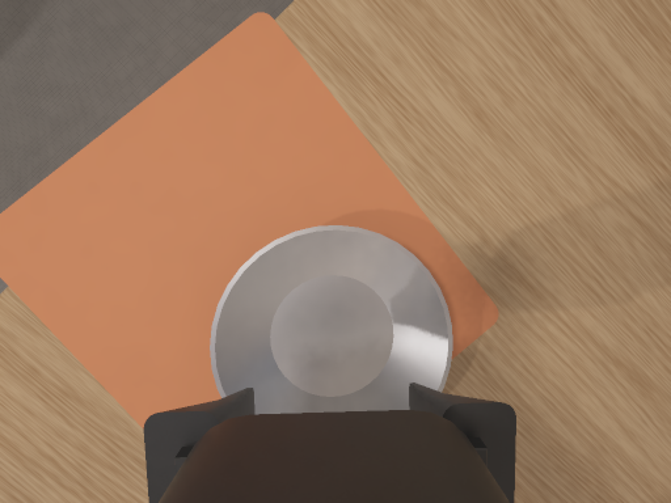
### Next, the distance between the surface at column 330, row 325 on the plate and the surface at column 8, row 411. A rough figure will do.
Measured in 3D, the distance from the surface at column 330, row 325 on the plate to the surface at column 8, row 411 is 22cm.

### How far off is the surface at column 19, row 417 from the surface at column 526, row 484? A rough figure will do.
The vector from the surface at column 526, row 484 to the surface at column 19, row 417 has a length of 36cm.

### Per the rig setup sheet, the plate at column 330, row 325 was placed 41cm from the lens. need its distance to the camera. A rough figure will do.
The depth of the plate at column 330, row 325 is 41cm.

